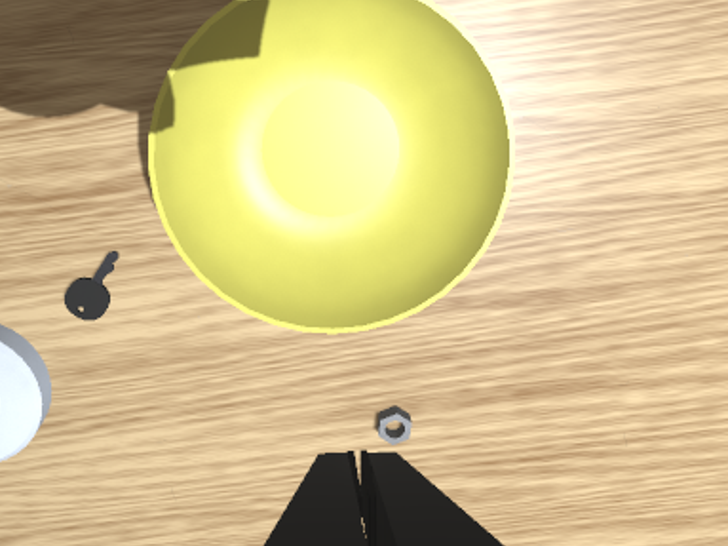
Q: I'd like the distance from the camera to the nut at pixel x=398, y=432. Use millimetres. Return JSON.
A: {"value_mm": 481}
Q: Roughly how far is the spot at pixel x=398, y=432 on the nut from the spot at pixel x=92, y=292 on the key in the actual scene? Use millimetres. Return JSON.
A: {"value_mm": 205}
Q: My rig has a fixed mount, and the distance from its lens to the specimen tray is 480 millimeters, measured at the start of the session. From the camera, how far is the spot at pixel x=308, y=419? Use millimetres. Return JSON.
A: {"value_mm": 480}
